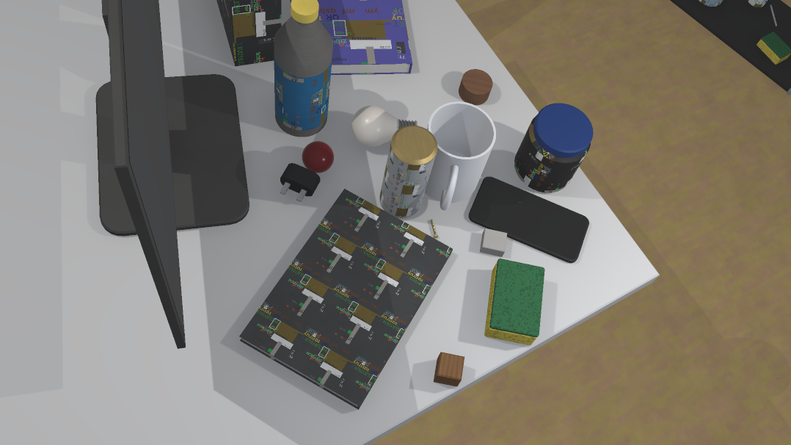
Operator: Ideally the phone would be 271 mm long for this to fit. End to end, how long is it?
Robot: 147 mm.
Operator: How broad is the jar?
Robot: 77 mm.
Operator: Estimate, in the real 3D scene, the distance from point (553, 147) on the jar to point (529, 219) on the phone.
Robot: 104 mm.
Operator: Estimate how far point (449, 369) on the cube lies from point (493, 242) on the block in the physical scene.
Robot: 179 mm.
